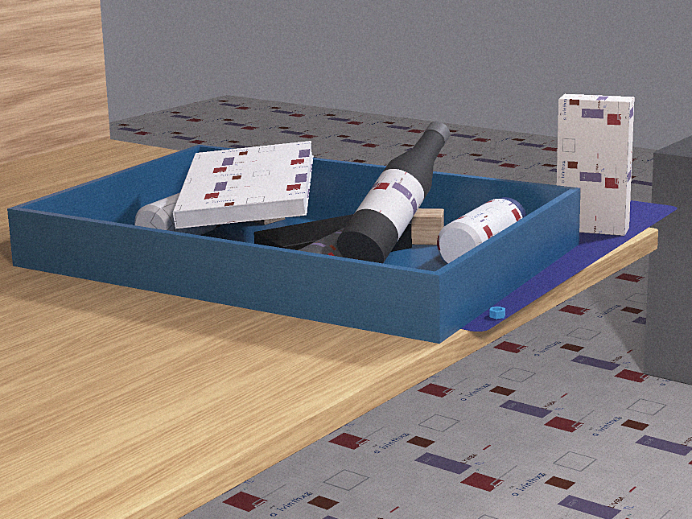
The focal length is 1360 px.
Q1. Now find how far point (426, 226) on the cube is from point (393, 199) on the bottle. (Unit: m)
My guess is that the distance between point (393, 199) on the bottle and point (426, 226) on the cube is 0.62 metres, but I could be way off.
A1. 0.17

